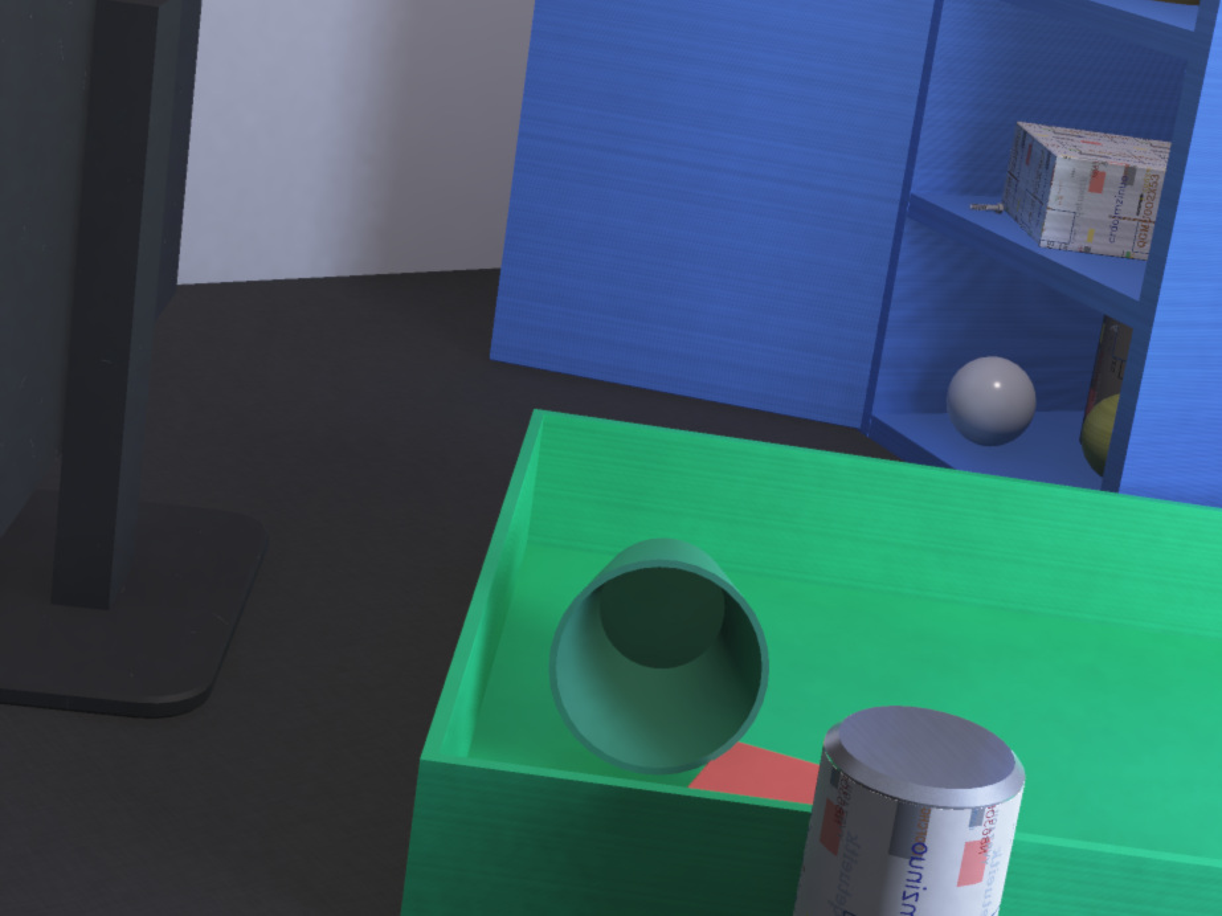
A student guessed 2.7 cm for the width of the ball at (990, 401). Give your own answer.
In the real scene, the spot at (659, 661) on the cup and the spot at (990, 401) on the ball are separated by 43.1 cm, point to point.
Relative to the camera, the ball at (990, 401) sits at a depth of 136.7 cm.
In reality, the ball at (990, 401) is 5.4 cm wide.
